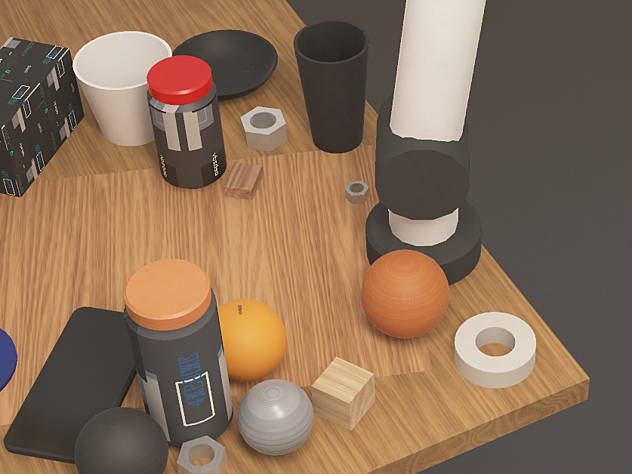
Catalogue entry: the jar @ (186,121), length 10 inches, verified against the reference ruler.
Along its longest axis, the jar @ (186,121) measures 10 inches.
